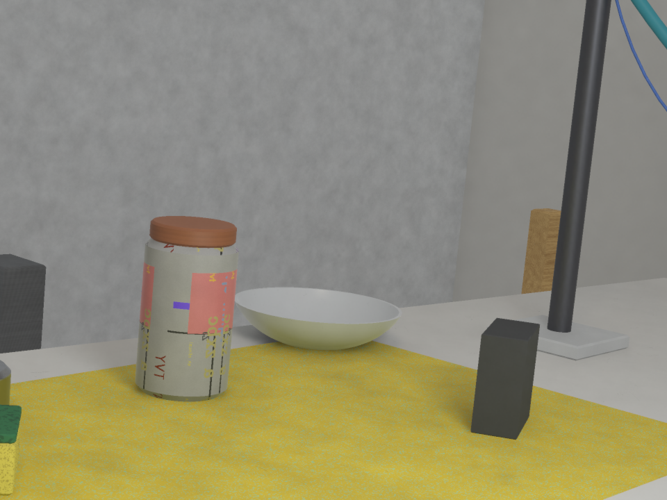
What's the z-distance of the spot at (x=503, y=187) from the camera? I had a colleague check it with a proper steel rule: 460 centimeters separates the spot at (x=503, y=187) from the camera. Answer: 460 centimeters.
